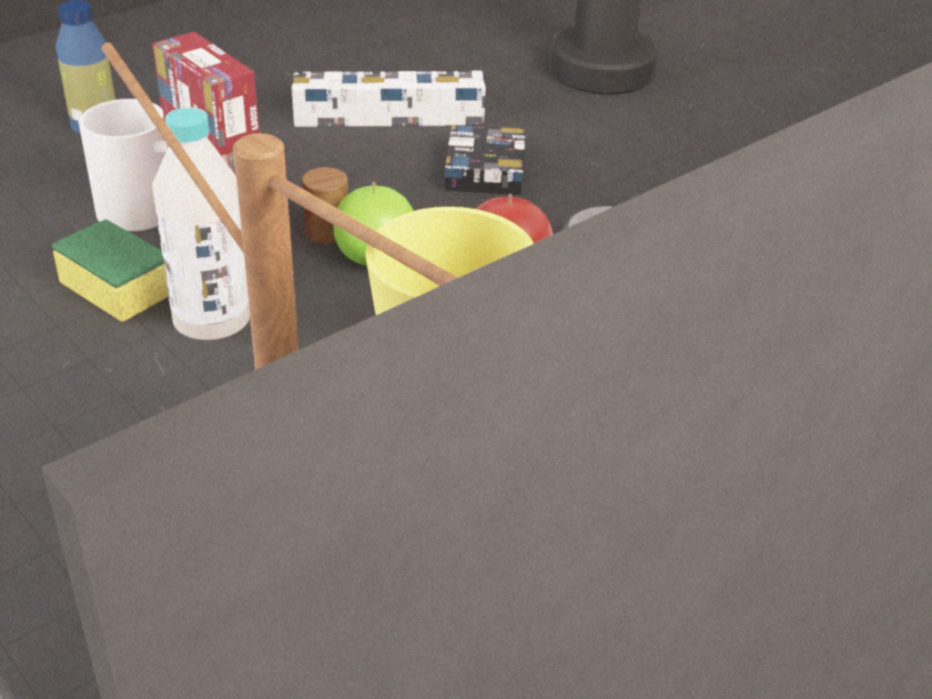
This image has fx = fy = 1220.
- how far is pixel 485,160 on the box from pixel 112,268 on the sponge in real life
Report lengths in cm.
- about 37.6 cm
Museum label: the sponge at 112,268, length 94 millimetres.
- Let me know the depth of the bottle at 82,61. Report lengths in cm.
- about 117.1 cm
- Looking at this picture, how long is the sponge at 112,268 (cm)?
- 9.4 cm
